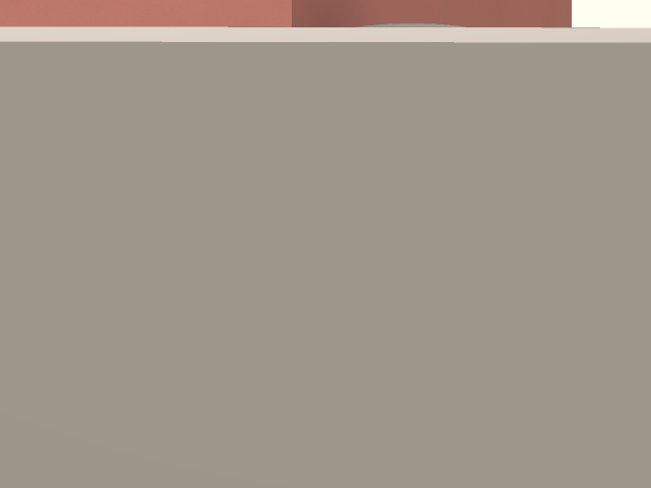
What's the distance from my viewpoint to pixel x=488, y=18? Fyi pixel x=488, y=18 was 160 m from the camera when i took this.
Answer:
That 160 m doesn't fit this picture. I'd estimate 1.88 m.
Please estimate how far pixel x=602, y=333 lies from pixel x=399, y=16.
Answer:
approximately 0.59 m
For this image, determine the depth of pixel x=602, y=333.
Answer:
approximately 1.21 m
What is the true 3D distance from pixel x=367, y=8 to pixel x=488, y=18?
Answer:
approximately 0.13 m
